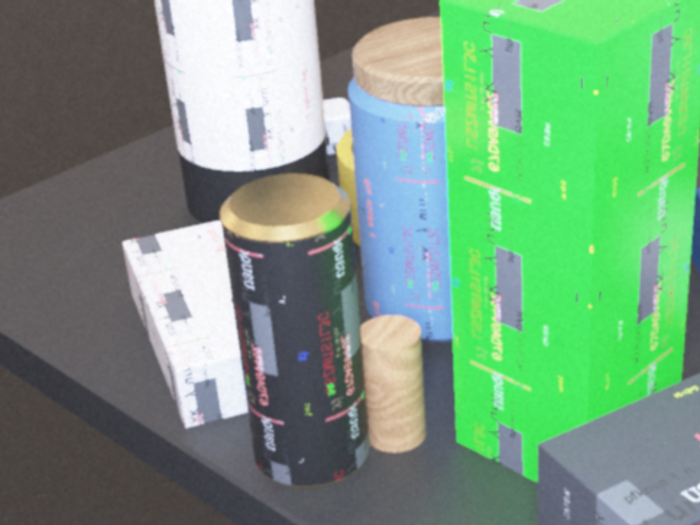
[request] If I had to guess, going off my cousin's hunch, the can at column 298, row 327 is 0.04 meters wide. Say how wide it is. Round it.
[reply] 0.05 meters
